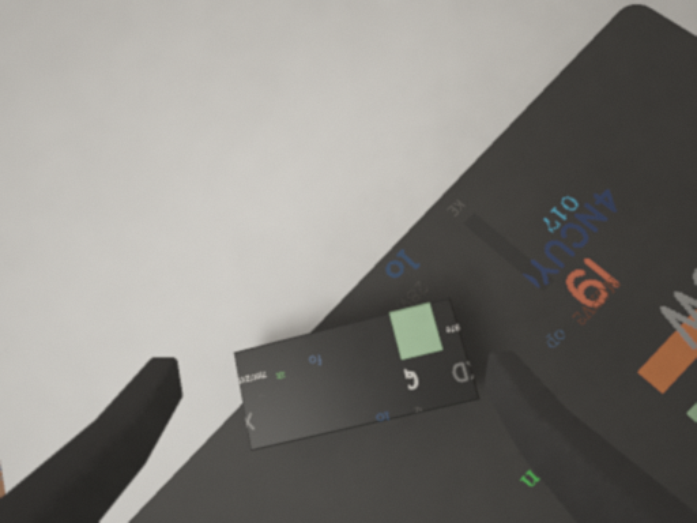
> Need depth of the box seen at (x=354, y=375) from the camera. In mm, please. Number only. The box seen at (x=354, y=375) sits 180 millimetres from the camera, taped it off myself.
180
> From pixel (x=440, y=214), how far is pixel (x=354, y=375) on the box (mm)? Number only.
94
